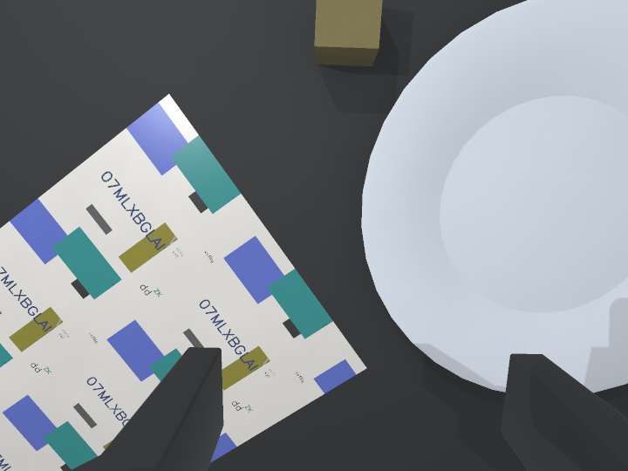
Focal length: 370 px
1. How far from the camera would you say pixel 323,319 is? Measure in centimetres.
23.7
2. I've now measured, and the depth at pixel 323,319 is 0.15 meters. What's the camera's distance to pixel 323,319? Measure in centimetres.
15
